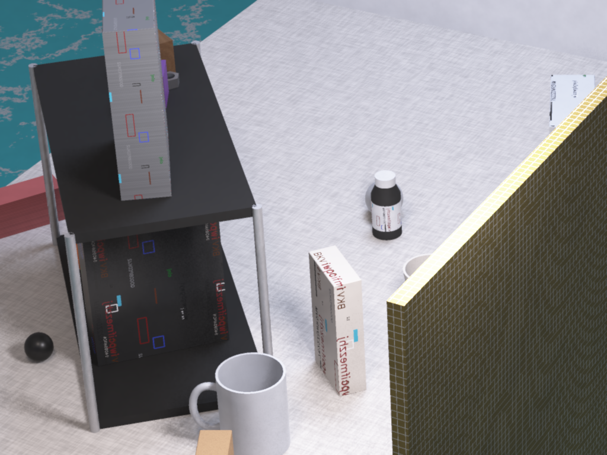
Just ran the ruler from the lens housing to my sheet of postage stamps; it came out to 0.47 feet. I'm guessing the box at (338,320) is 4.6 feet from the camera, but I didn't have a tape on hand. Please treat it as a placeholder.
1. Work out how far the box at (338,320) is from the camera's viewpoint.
Estimated at 8.7 feet.
